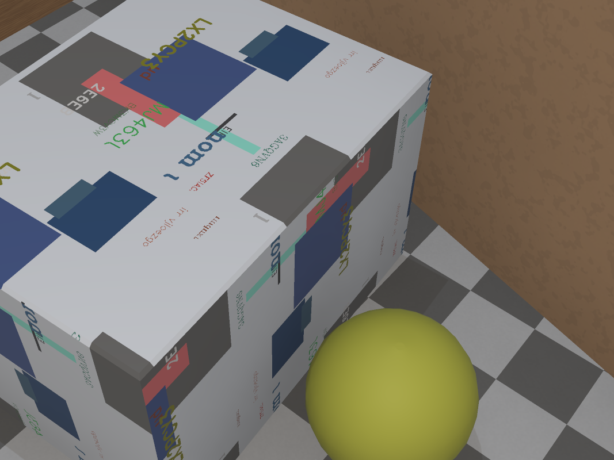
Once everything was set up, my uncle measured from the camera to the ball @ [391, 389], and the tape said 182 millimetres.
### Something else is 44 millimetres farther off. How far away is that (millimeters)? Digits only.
226

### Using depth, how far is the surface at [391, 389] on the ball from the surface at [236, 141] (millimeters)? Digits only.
62

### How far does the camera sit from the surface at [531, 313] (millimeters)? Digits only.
242

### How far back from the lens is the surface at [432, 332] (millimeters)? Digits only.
192

